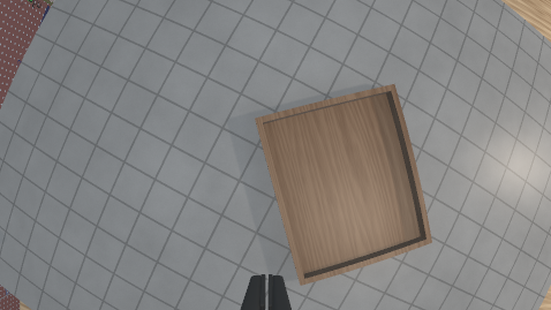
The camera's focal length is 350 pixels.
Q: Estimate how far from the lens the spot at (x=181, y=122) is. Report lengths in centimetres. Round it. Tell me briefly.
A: The camera sees the spot at (x=181, y=122) at a depth of 24 cm.
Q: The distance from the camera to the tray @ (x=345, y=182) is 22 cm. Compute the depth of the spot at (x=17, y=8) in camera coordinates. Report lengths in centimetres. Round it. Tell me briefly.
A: The spot at (x=17, y=8) is at a depth of 39 cm.
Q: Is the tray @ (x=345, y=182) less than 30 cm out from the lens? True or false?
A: True
